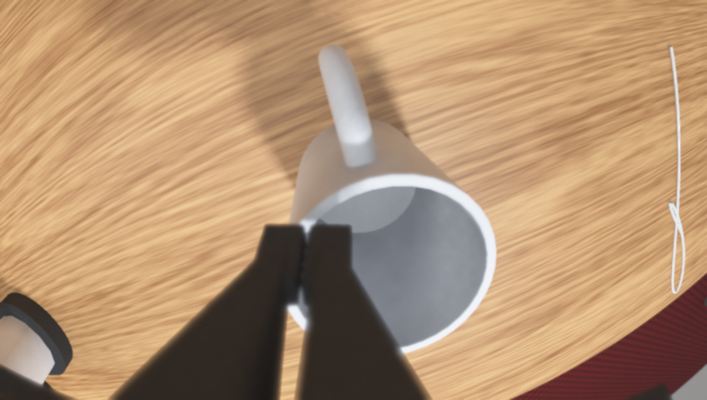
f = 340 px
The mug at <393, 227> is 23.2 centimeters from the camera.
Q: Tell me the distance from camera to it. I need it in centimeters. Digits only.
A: 23.2
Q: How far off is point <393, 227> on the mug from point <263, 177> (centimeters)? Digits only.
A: 9.3
